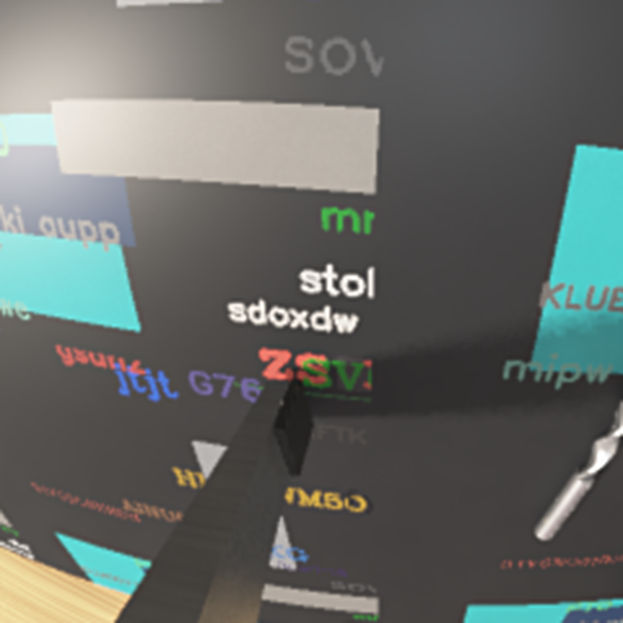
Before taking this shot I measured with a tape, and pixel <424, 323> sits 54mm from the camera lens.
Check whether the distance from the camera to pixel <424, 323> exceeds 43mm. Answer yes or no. yes
